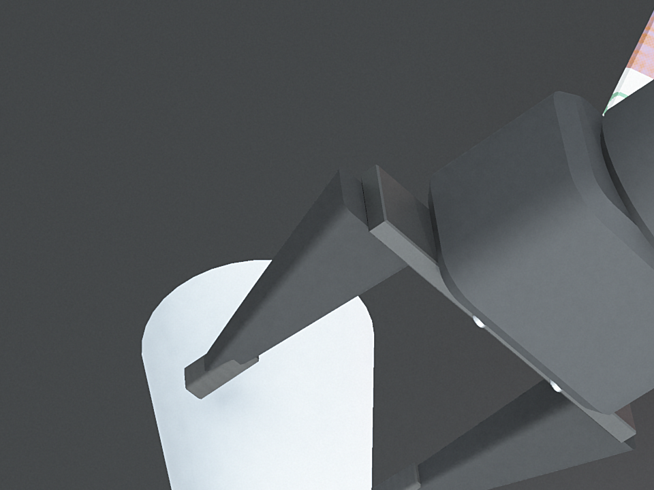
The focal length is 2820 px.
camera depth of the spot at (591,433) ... 786 mm
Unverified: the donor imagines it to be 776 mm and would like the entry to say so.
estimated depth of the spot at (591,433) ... 786 mm
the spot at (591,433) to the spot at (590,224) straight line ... 96 mm
